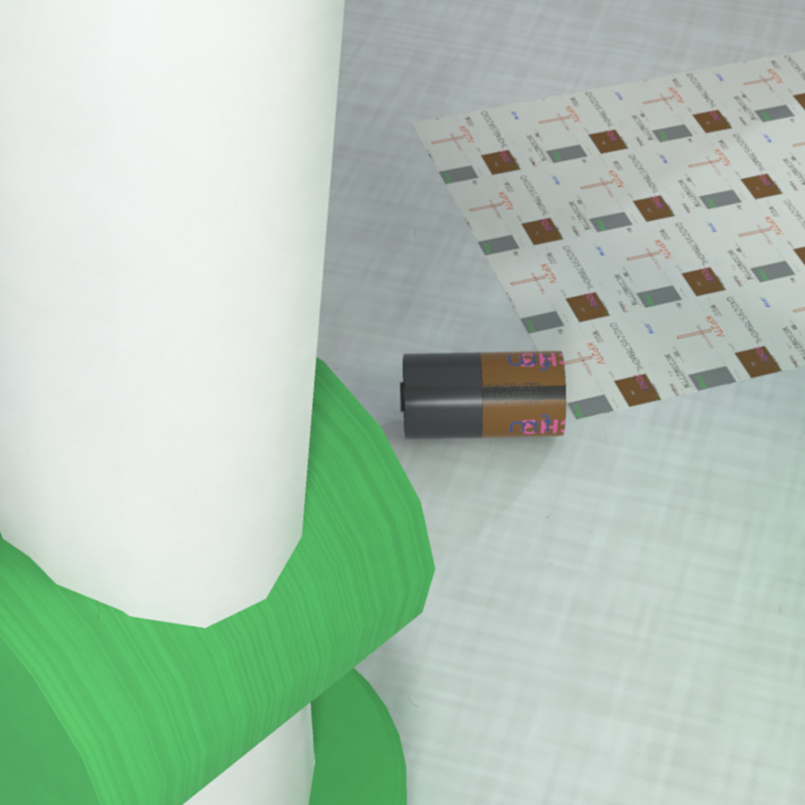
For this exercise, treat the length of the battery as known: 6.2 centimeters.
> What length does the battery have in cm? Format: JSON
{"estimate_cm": 6.2}
